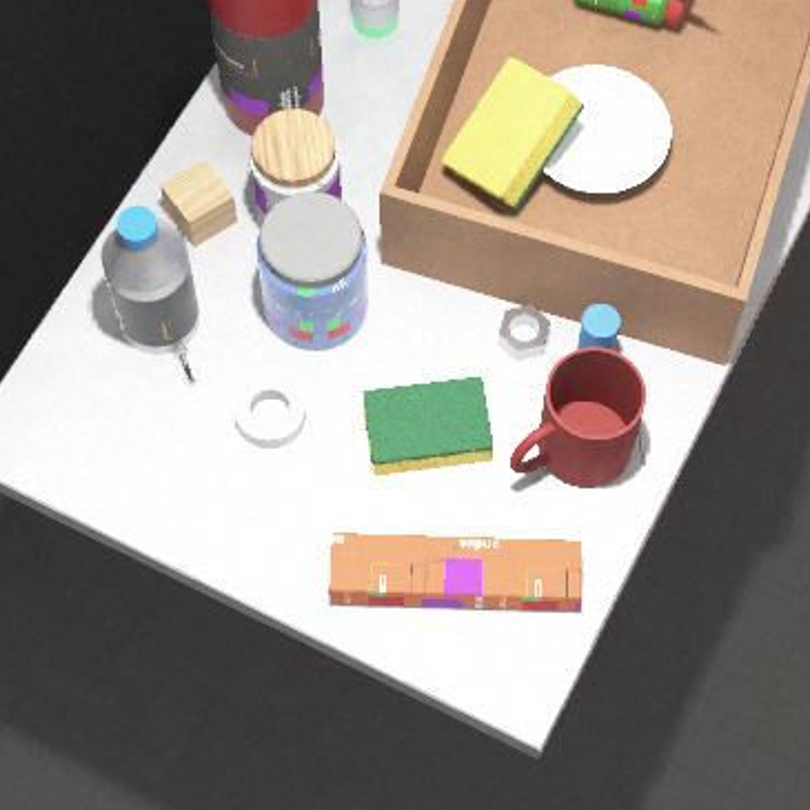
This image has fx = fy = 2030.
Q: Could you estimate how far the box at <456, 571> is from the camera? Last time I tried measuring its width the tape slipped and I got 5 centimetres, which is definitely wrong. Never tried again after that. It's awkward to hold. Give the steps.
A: True span ≈ 5.3 cm
Edges: (455, 607), (457, 538)
Apparent span = √((457 - 455)² + (607 - 538)²) = 69 px
Distance = focal length × true span / apparent span = 2030 × 5.3 / 69 = 155.9 cm
